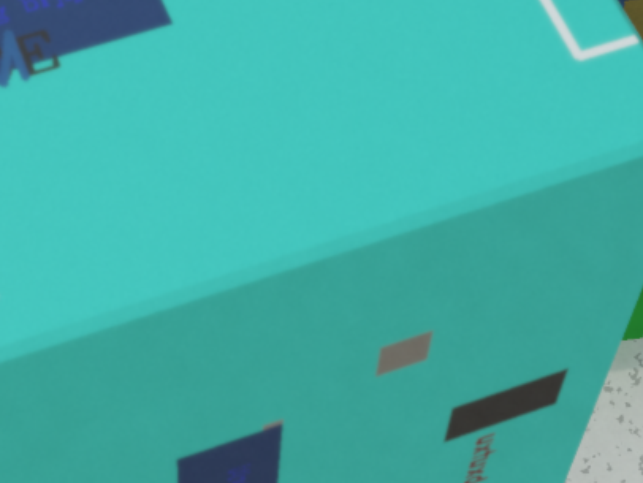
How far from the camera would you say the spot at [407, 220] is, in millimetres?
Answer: 137 millimetres.
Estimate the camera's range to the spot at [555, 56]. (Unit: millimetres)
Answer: 146 millimetres.
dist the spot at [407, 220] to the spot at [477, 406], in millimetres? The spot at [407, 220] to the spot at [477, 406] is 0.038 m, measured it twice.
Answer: 38 millimetres.
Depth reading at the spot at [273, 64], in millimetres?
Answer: 145 millimetres.
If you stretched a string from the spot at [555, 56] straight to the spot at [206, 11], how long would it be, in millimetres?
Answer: 27 millimetres.
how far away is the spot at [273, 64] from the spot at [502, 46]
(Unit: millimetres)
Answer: 18 millimetres.
